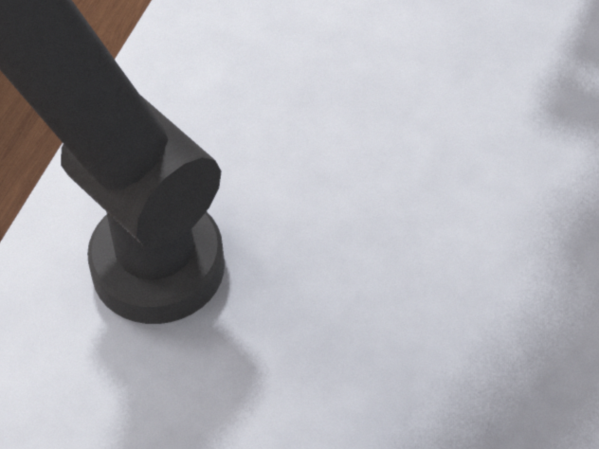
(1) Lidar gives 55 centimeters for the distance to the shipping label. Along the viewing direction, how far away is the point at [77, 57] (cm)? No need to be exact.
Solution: The camera is 114 centimeters from the point at [77, 57].
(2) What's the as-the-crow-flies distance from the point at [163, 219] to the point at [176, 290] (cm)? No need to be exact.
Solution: roughly 11 centimeters
